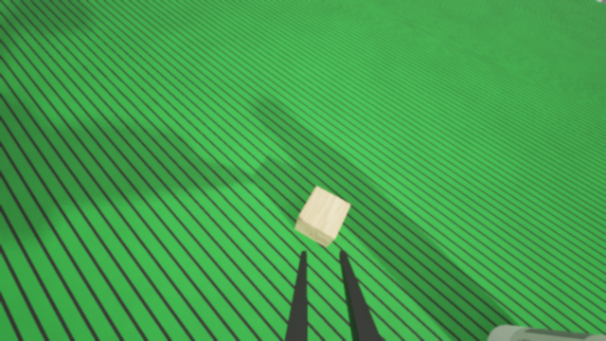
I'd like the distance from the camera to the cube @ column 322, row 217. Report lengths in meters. About 0.14 m
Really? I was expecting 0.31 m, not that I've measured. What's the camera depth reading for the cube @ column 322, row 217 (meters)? About 0.14 m
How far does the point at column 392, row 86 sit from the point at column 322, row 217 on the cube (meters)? About 0.21 m
